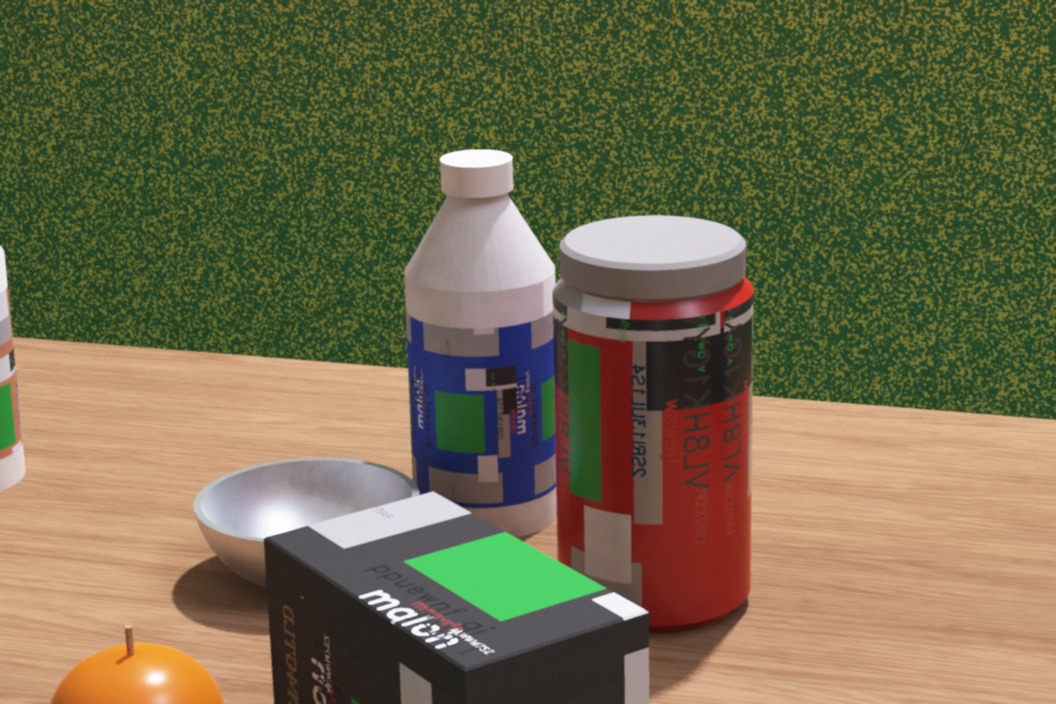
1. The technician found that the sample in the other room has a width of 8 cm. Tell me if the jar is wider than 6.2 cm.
Yes
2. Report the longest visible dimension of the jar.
16.1 cm
